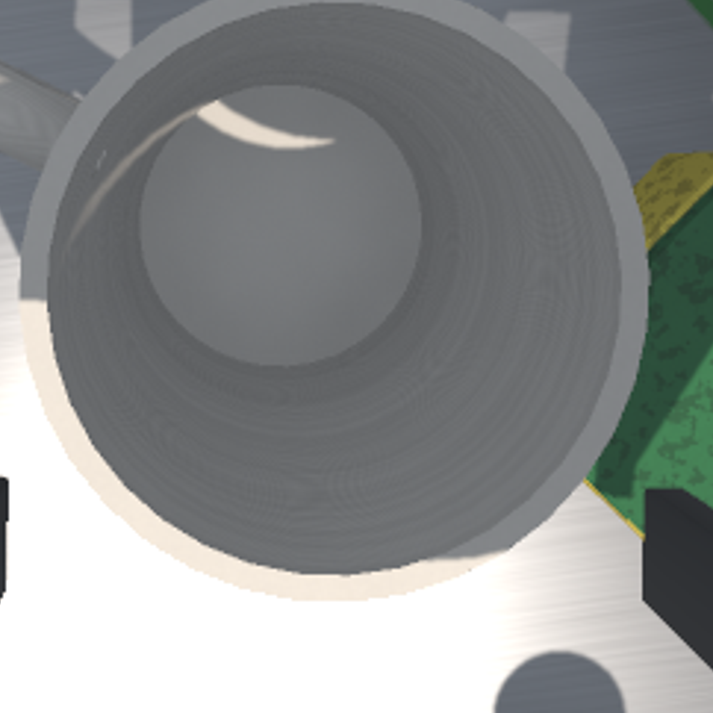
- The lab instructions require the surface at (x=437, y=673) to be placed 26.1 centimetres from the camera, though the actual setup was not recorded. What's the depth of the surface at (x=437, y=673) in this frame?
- Approx. 19.7 centimetres.
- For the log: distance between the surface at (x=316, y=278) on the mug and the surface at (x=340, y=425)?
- Approx. 4.4 centimetres.
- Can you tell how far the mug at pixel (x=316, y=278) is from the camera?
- Approx. 16.5 centimetres.
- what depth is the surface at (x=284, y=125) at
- Approx. 15.5 centimetres.
